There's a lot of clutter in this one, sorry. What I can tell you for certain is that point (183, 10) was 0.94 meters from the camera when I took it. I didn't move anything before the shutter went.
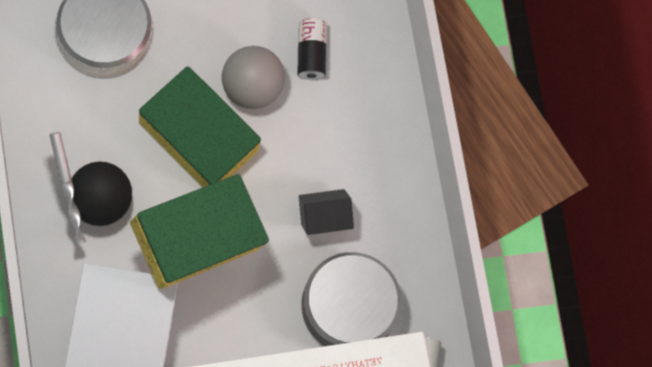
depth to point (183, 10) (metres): 0.94
